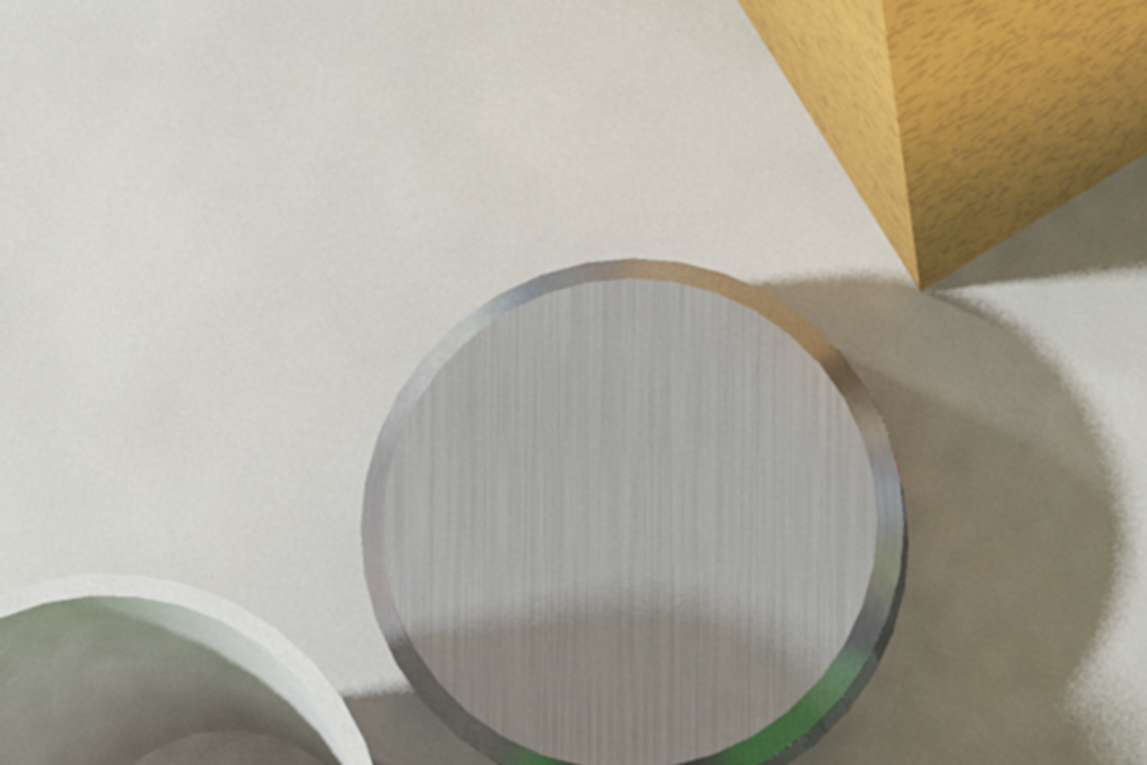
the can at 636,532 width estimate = 8.6 cm
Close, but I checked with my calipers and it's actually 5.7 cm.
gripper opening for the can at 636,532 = 5.7 cm
